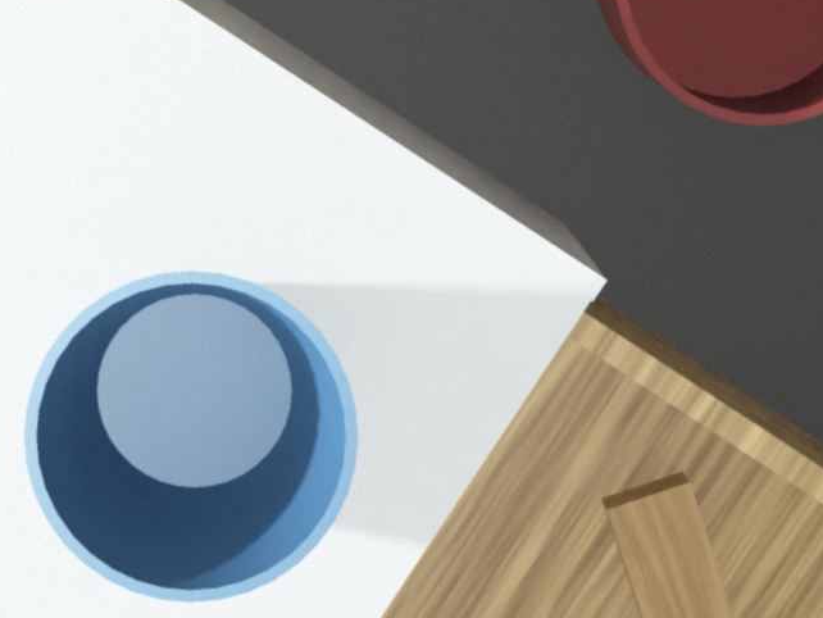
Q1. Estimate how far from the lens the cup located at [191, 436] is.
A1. Somewhere near 1156 mm.

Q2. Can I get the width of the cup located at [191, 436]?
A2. That'd be about 80 mm.

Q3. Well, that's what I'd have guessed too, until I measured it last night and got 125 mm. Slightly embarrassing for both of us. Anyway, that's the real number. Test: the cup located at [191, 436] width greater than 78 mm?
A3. Yes.

